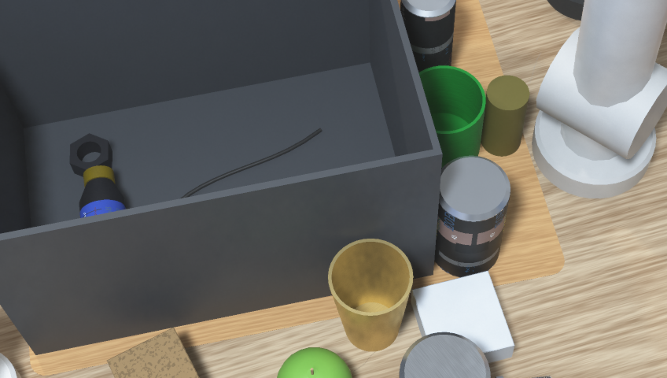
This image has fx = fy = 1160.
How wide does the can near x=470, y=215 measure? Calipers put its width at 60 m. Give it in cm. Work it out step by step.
60 m can't be right, so I'll go by the picture.
Distance ≈ 102.1 cm
Opposite edges: (438, 214), (505, 219)
Size in the image = √((505 - 438)² + (219 - 214)²) = 67 px
Actual size = distance · size in the image / focal length = 102.1 · 67 / 1160 = 5.9 cm
